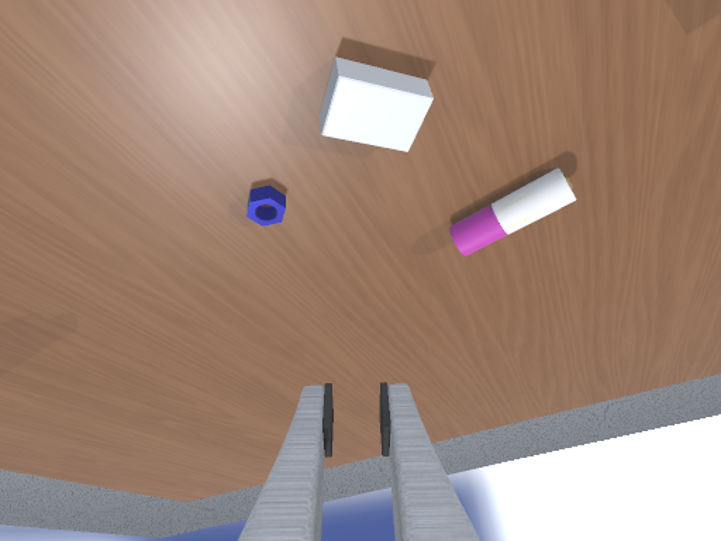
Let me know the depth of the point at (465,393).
Roughly 52.9 cm from the viewpoint.
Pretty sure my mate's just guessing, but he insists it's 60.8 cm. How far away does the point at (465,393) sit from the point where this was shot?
It's about 52.9 cm away.
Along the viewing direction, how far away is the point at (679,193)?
The point at (679,193) sits about 28.8 cm away.
